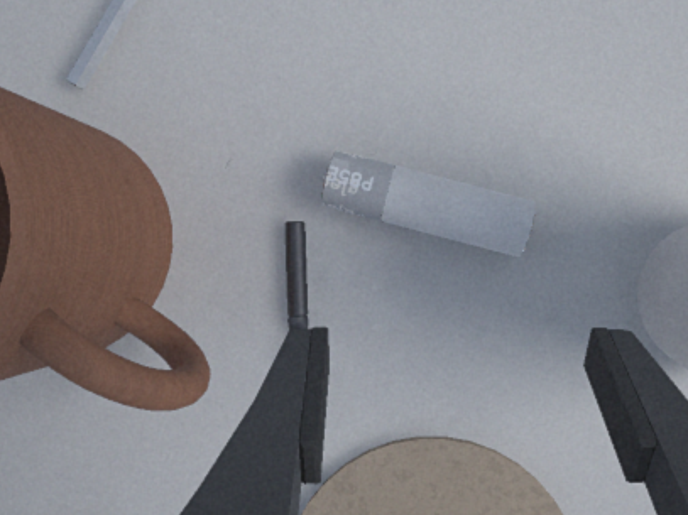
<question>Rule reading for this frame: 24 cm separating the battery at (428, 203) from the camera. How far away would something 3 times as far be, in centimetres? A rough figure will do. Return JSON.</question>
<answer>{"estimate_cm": 72}</answer>
